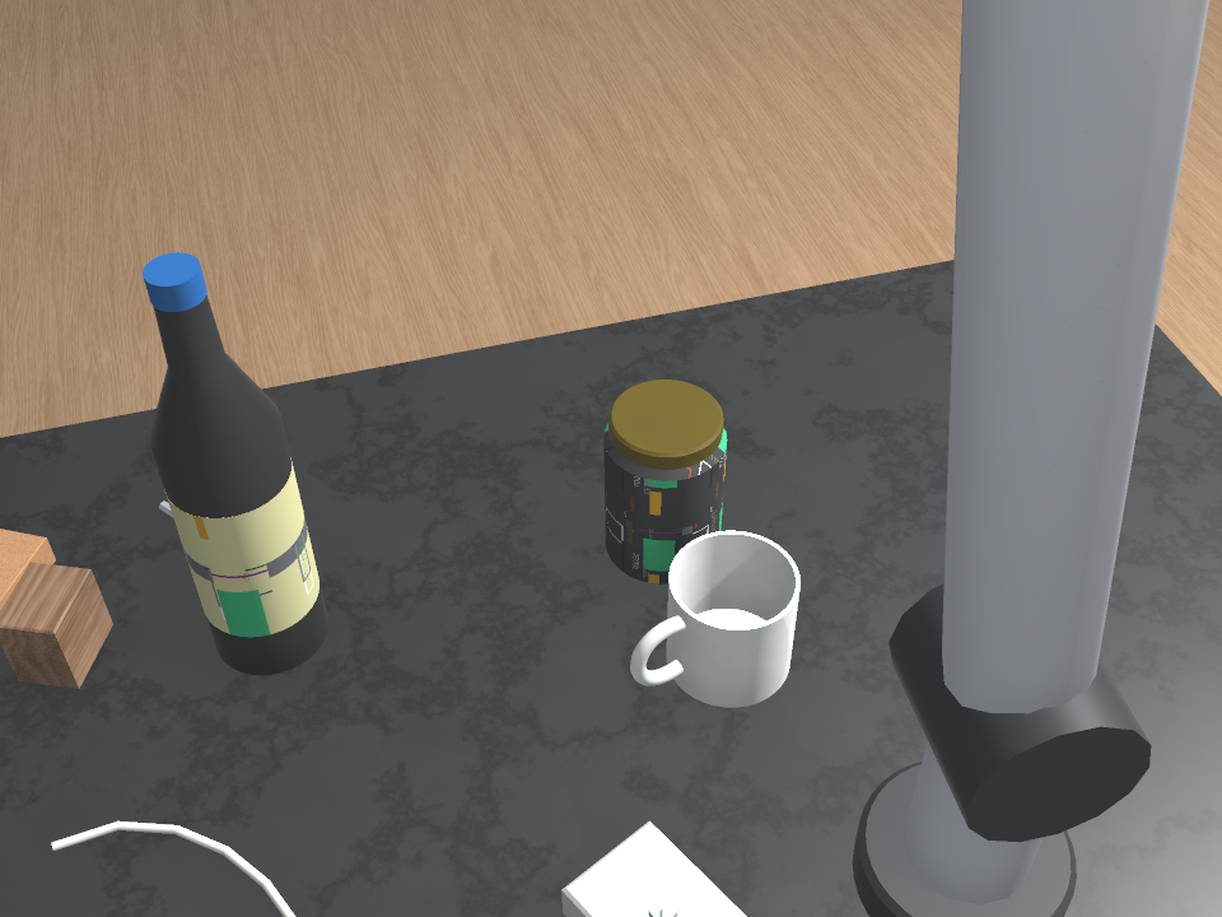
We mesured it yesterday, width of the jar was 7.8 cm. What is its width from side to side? In reality, the jar is 7.8 cm wide.
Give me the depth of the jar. The camera is separated from the jar by 89.8 cm.
